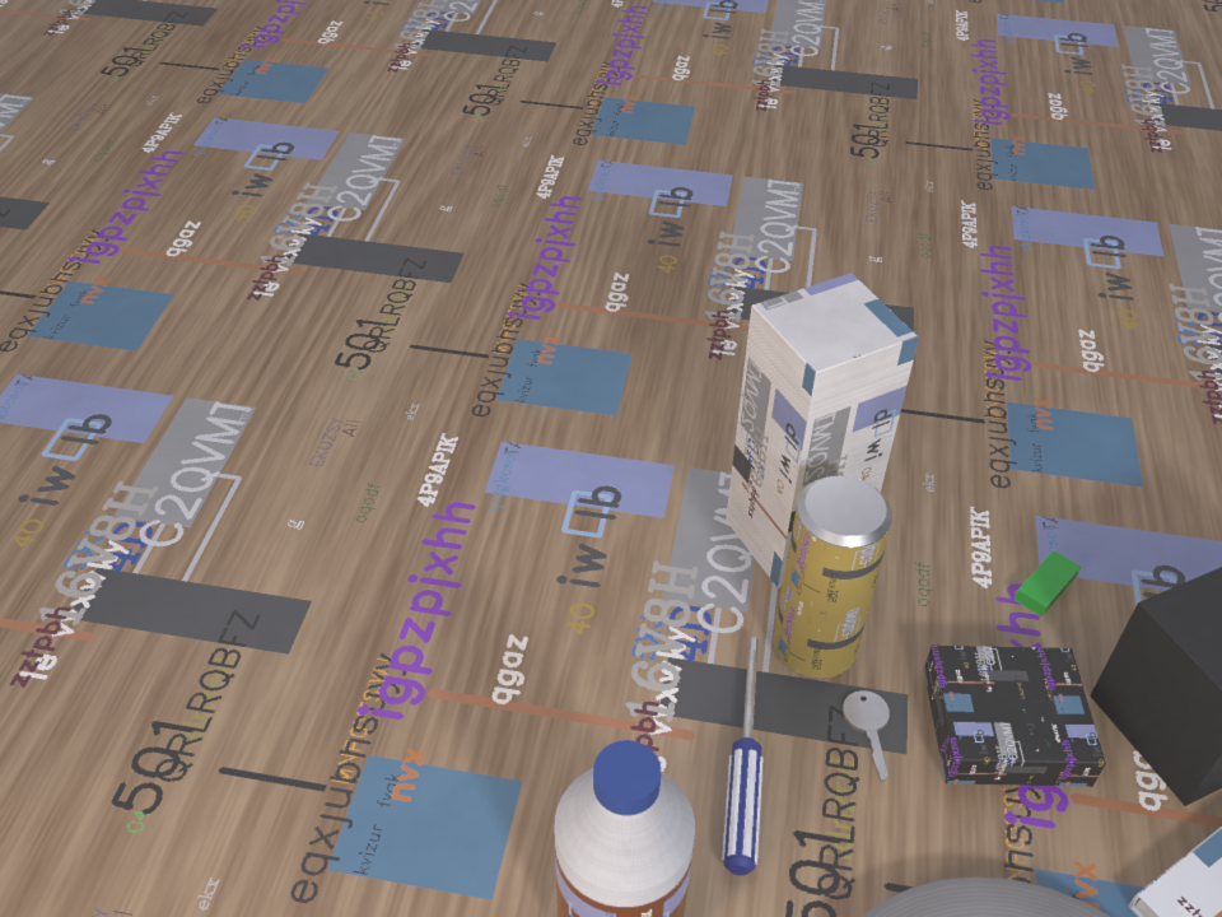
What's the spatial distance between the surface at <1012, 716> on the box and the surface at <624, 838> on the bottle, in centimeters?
28.5 cm
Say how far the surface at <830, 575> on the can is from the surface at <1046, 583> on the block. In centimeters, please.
20.1 cm
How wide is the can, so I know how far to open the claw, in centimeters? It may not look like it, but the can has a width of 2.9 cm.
2.9 cm
